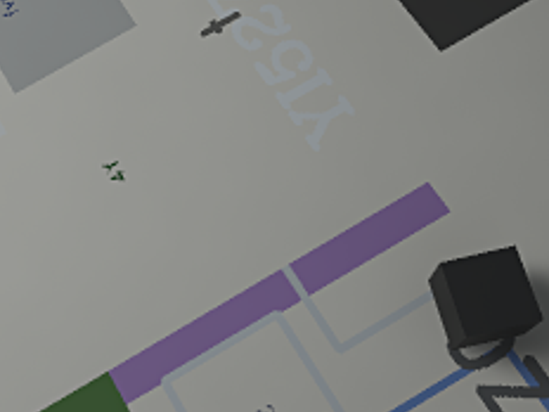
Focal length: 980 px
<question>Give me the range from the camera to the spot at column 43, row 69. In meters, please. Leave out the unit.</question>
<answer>0.364</answer>
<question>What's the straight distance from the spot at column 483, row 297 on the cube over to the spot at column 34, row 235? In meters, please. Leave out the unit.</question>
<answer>0.152</answer>
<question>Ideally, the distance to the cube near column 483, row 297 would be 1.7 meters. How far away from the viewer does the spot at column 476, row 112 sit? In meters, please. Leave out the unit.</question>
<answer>0.362</answer>
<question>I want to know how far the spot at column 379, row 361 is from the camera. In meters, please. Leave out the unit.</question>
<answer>0.334</answer>
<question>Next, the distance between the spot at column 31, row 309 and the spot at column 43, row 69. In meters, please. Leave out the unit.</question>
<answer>0.093</answer>
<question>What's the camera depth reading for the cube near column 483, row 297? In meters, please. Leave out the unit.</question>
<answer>0.317</answer>
